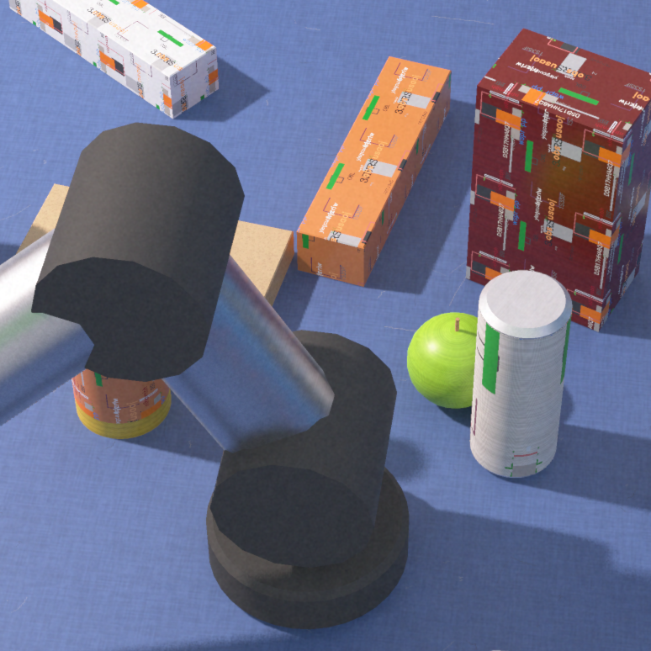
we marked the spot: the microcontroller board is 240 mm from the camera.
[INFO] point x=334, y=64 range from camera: 1513 mm
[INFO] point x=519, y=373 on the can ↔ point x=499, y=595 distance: 131 mm
